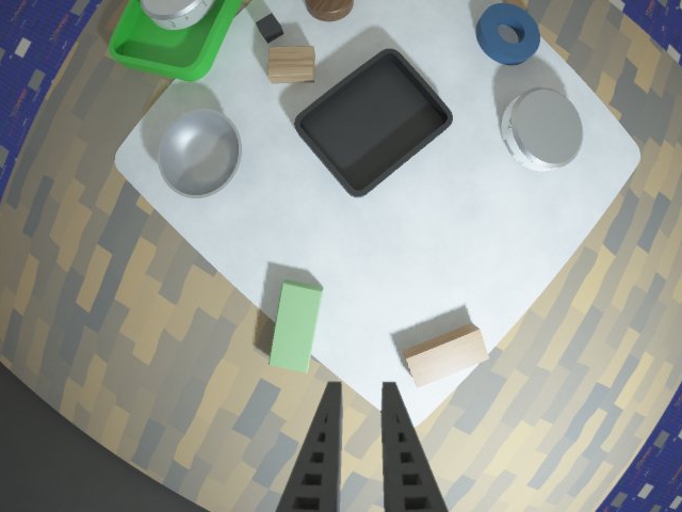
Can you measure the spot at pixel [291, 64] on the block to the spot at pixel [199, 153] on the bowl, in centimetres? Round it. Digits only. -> 13
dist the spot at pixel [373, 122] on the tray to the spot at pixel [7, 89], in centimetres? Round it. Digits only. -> 175
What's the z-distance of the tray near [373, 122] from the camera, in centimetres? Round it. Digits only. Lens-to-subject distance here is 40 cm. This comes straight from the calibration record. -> 40
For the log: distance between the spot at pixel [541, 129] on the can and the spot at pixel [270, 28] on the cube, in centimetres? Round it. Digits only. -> 29
